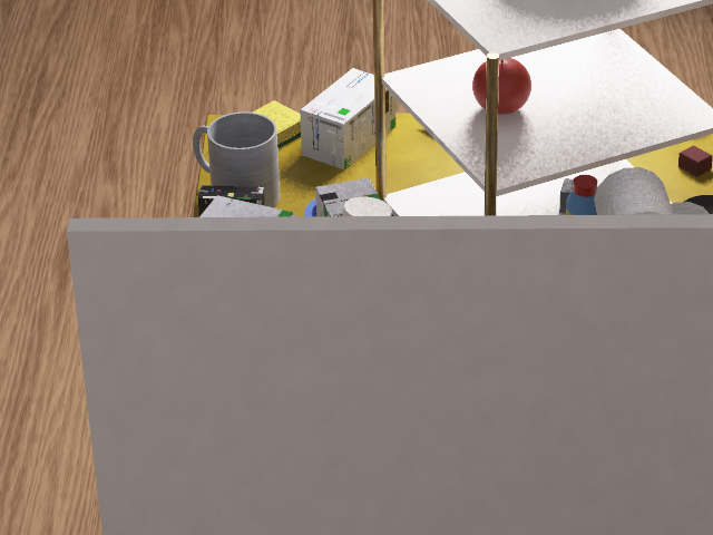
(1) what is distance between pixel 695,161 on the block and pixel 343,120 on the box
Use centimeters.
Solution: The segment joining pixel 695,161 on the block and pixel 343,120 on the box has a length of 46 cm.
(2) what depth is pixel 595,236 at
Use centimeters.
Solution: Pixel 595,236 sits 189 cm from the camera.
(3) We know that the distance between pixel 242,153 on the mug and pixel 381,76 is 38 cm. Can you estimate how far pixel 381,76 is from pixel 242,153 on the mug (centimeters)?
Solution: The direct distance between pixel 242,153 on the mug and pixel 381,76 works out to 38 cm.
